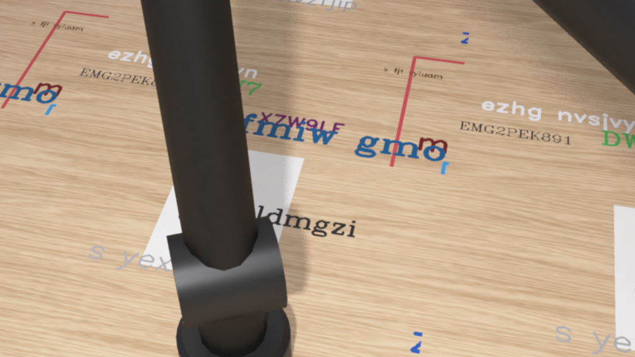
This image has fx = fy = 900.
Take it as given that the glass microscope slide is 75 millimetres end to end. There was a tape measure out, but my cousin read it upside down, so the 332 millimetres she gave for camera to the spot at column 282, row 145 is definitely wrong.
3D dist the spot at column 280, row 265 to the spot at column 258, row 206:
183 millimetres.
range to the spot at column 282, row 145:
713 millimetres.
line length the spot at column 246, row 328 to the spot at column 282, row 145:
224 millimetres.
